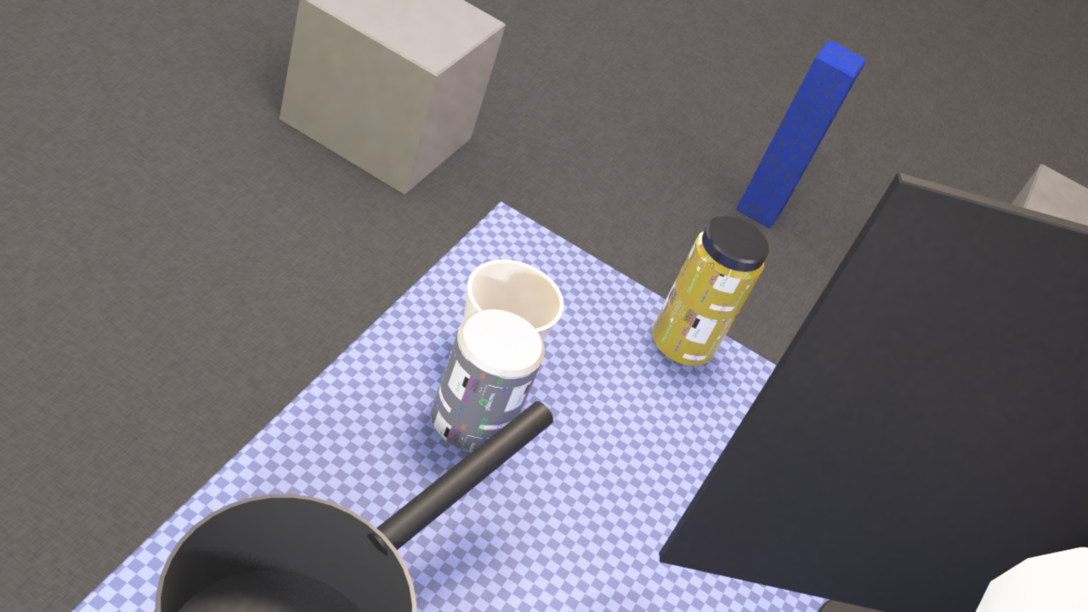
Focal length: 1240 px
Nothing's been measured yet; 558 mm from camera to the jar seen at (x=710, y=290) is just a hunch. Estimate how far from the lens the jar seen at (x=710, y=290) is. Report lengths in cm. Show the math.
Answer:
Physical span ≈ 15.4 cm
Endpoints: (670, 358), (747, 222)
Apparent span = √((747 − 670)² + (358 − 222)²) = 156 px
Distance = focal length × physical span / apparent span = 1240 × 15.4 / 156 = 122.4 cm
